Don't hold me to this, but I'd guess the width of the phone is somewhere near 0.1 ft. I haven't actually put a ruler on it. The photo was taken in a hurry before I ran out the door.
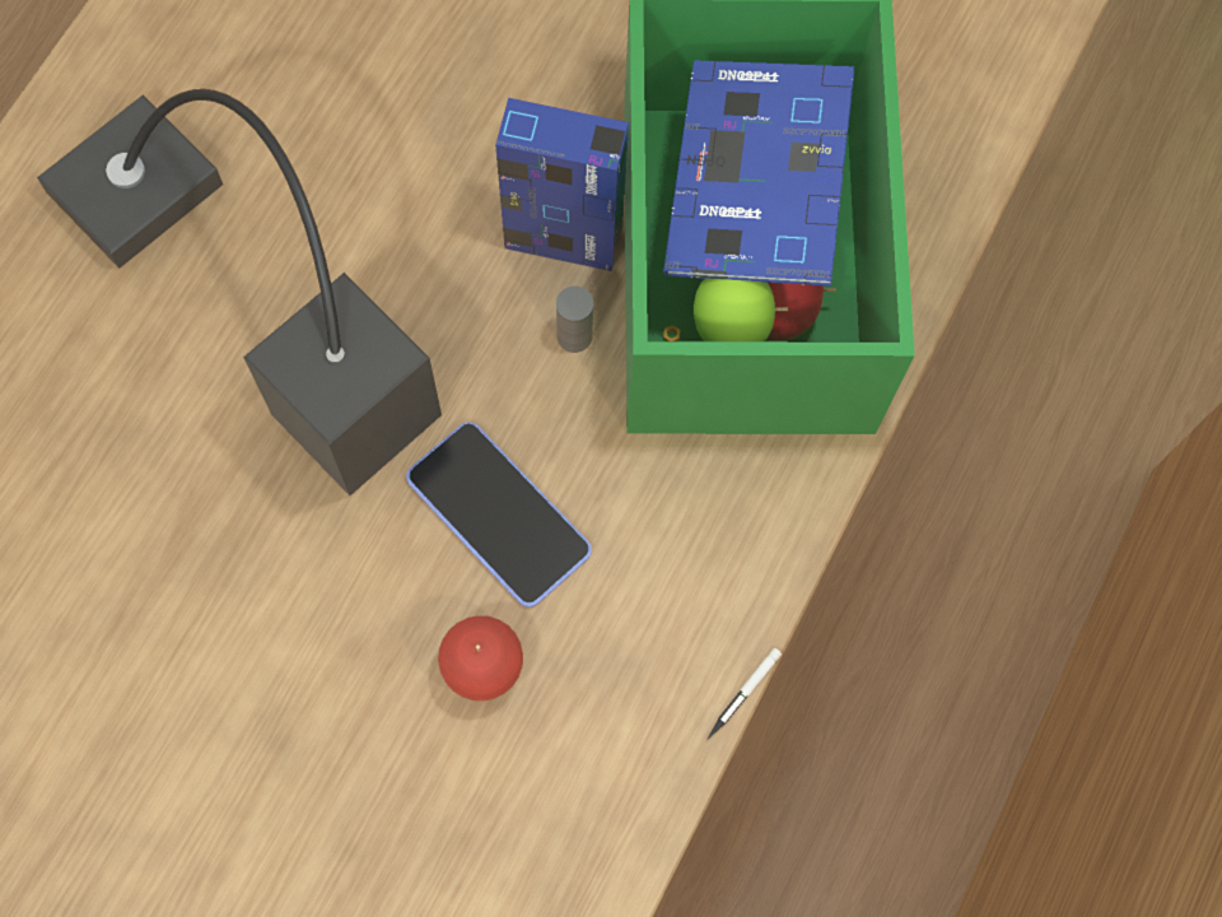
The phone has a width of 0.2 ft.
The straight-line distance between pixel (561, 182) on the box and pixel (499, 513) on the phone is 0.9 ft.
